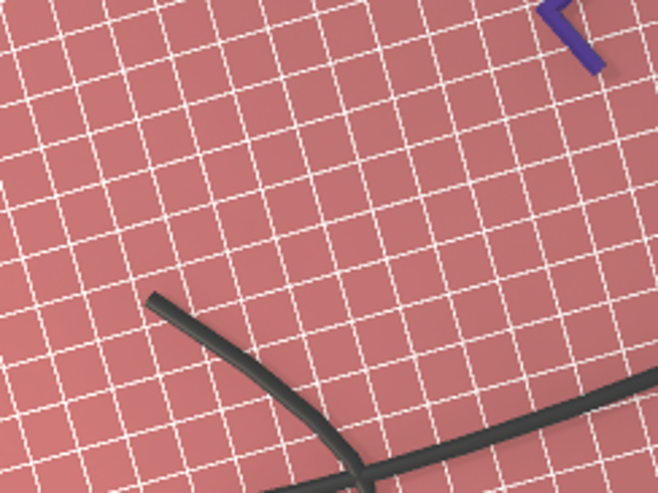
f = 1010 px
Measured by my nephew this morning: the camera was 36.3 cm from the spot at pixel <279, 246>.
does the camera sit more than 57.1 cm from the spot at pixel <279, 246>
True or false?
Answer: false
